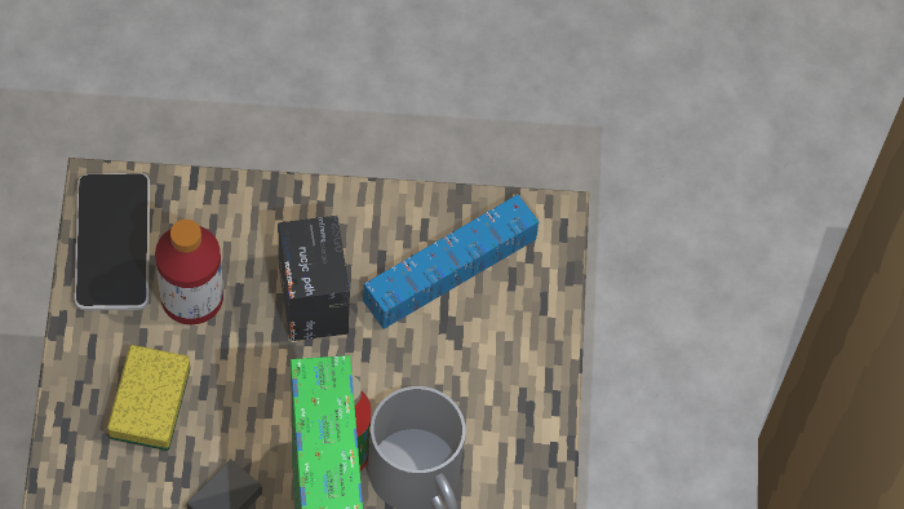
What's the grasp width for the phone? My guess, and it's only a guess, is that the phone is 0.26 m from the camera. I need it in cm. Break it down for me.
Distance ≈ 254.5 cm
Opposite edges: (76, 241), (149, 241)
Size in pixels = 149 - 76 = 73 px
Focal length ≈ 2450 px
True size = distance * size in pixels / focal length = 254.5 * 73 / 2450 = 7.6 cm
